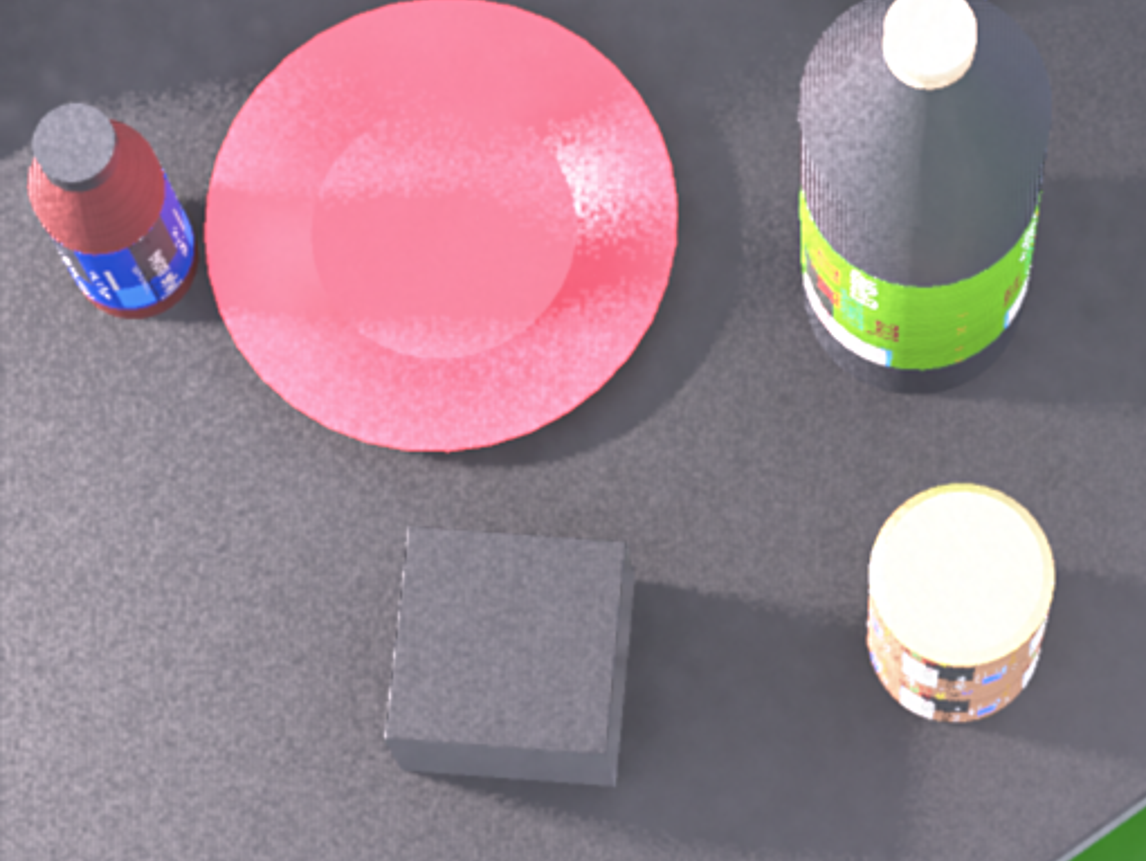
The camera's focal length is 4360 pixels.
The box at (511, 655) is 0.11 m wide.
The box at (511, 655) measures 0.11 m across.
